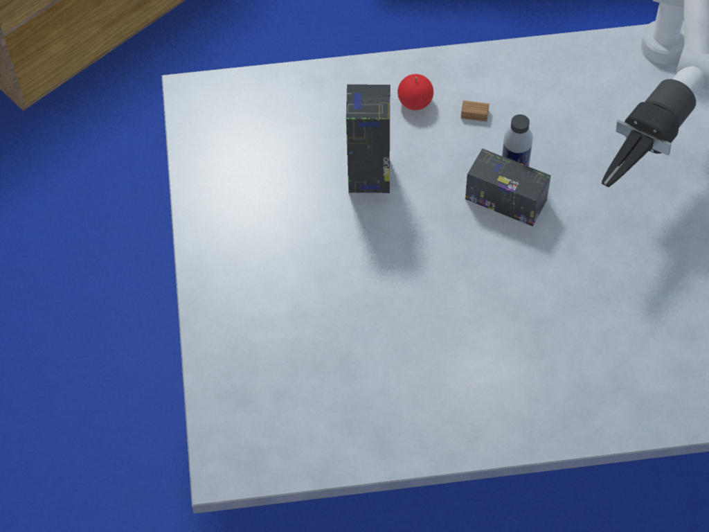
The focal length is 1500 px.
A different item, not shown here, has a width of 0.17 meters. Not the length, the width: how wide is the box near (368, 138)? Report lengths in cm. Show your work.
Distance ~ 238.1 cm
Endpoints: (346, 138), (389, 138)
Apparent size = 389 - 346 = 43 px
Physical size = distance * apparent size / focal length = 238.1 * 43 / 1500 = 6.8 cm
